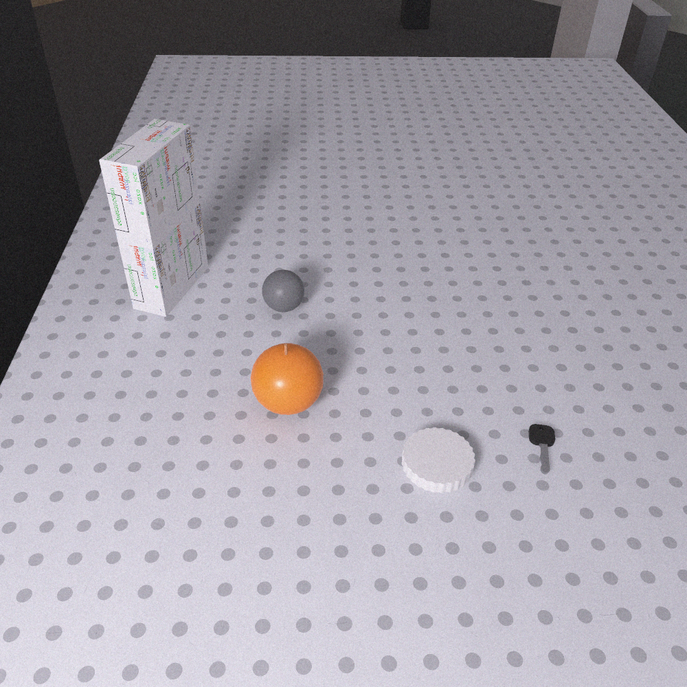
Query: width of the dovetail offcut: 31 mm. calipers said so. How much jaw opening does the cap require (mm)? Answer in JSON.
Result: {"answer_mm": 57}
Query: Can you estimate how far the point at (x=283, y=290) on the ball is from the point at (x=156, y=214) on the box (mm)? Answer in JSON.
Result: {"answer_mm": 137}
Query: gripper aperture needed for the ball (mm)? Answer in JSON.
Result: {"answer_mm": 41}
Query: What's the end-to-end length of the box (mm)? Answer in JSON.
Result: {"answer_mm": 179}
